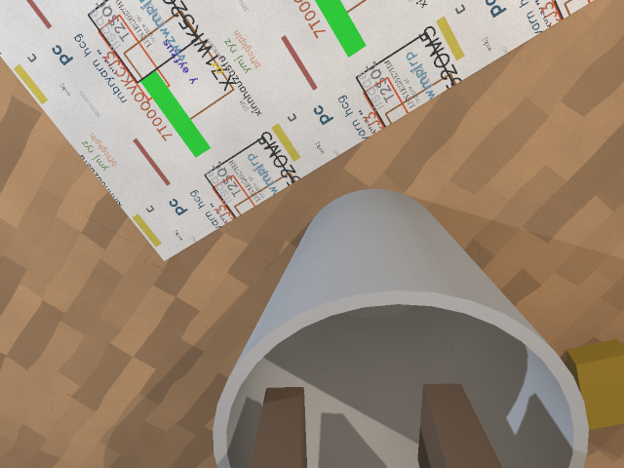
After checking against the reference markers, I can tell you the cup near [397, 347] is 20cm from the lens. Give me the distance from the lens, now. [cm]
20
